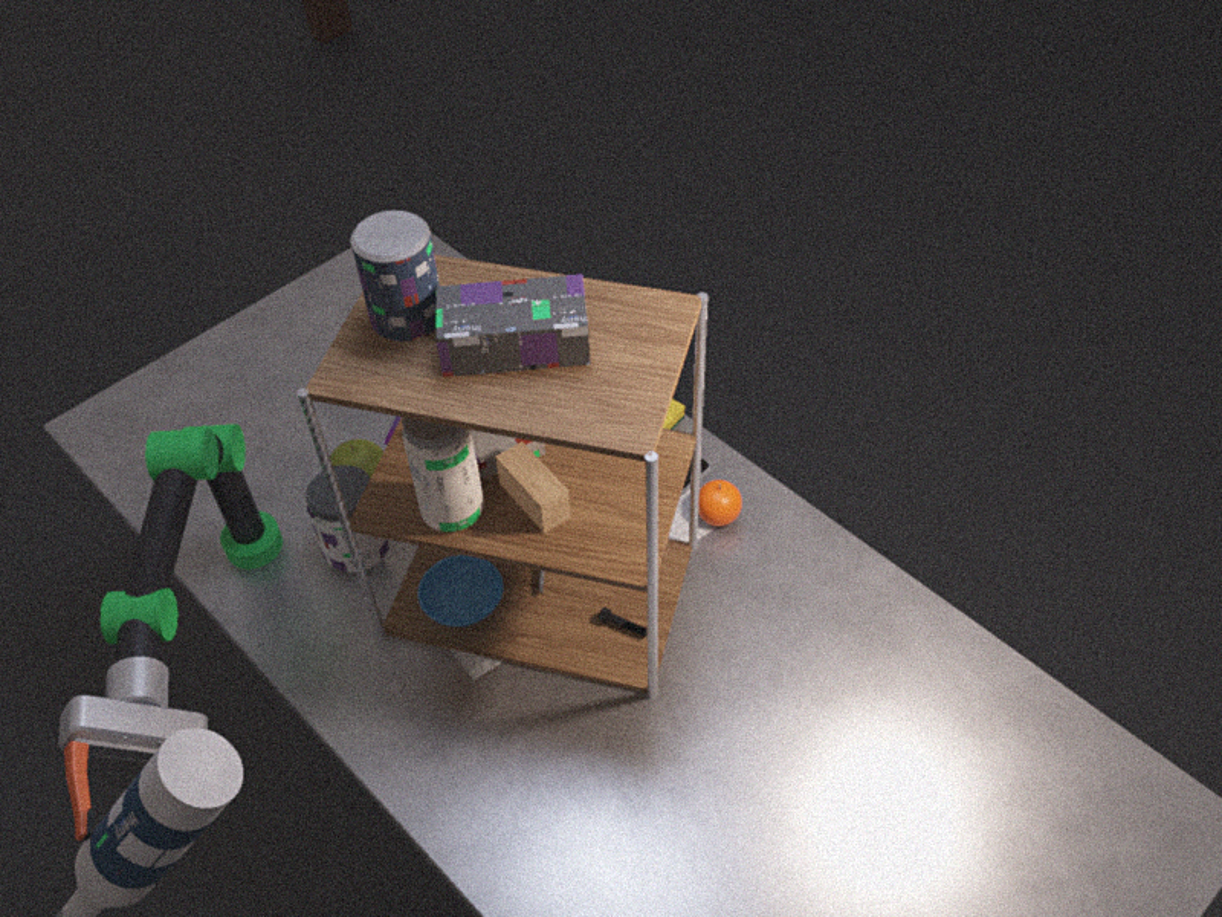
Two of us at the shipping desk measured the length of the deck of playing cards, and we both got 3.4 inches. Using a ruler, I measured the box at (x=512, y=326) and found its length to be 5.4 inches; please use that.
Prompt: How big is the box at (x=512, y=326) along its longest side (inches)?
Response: 5.4

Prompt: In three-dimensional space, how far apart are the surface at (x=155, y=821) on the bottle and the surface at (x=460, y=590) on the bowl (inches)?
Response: 20.3

